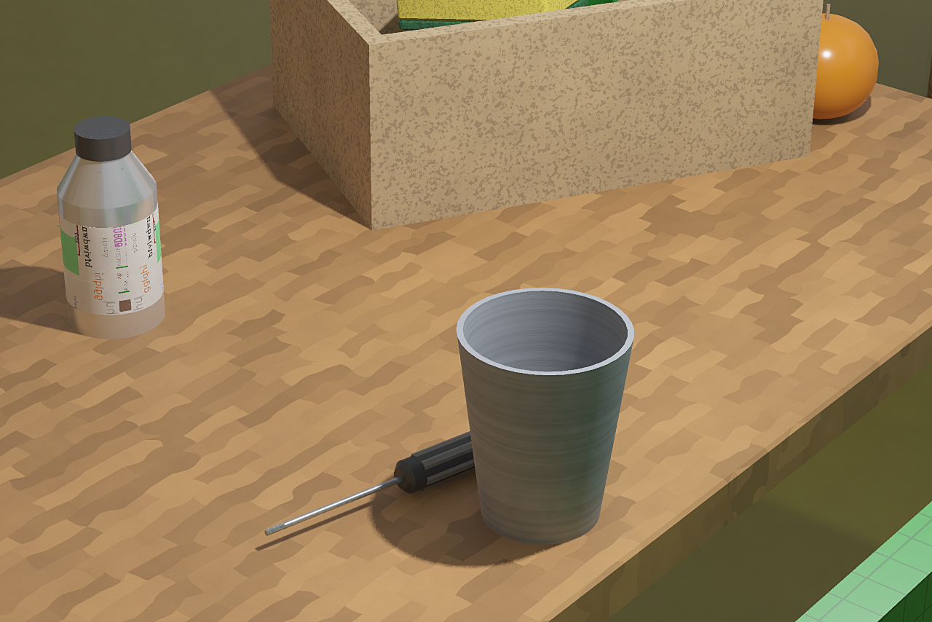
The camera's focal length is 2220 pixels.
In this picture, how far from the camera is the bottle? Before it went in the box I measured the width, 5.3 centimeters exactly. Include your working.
Real span ≈ 5.3 cm (your figure)
Endpoints: (60, 231), (158, 223)
Span in pixels = √((158 - 60)² + (231 - 223)²) = 98 px
Distance from the camera = focal length × real span / span in pixels = 2220 × 5.3 / 98 = 120.1 cm
